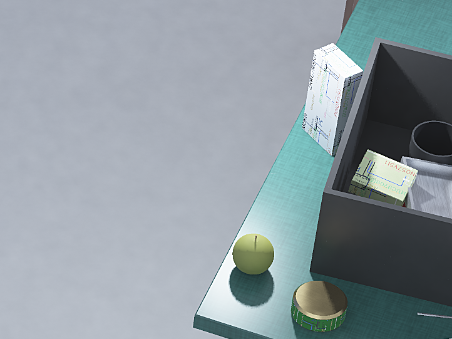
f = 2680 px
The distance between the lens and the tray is 4.28 m.
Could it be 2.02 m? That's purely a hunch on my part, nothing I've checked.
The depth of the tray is 4.28 m.
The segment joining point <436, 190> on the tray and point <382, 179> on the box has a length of 0.1 m.
